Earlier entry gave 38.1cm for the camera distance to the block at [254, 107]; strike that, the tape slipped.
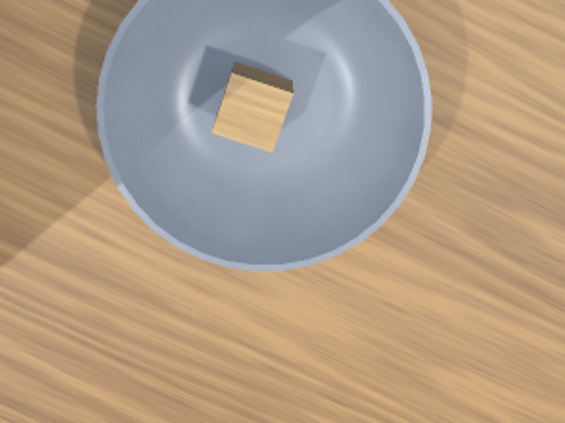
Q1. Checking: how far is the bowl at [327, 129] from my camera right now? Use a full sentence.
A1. The scene depth at the bowl at [327, 129] is 38.6cm.

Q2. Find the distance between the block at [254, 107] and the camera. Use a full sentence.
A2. The distance from the camera to the block at [254, 107] is 35.4cm.

